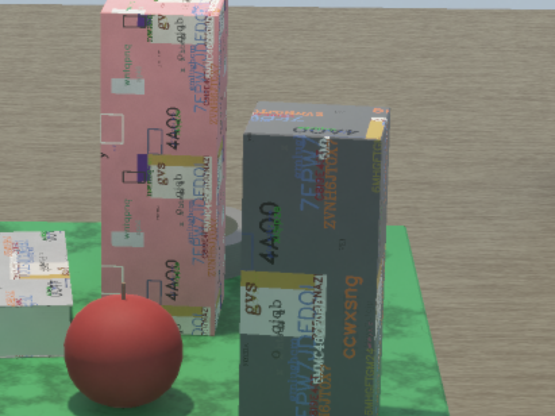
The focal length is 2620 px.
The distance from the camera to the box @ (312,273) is 1.5 metres.
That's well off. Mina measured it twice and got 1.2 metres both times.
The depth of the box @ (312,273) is 1.2 metres.
